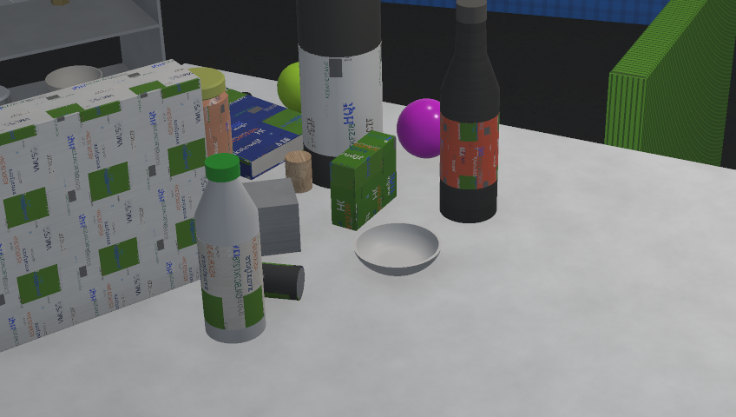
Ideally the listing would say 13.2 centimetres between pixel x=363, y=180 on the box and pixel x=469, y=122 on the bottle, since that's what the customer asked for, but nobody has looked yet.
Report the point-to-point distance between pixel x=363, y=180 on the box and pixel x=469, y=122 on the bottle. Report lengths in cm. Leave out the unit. 12.5
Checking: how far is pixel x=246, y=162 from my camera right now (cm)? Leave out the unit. 150.8
